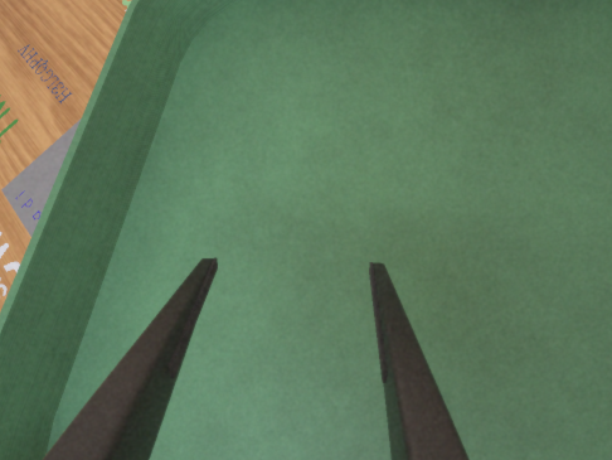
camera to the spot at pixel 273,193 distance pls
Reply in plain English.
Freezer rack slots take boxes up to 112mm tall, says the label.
The distance from the camera to the spot at pixel 273,193 is 202mm.

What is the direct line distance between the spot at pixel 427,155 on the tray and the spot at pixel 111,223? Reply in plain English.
Measured point to point, the spot at pixel 427,155 on the tray and the spot at pixel 111,223 are 161mm apart.

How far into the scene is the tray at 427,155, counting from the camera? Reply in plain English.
The range from the camera to the tray at 427,155 is 187mm.

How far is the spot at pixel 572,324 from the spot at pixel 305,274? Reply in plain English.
The spot at pixel 572,324 and the spot at pixel 305,274 are 111mm apart.

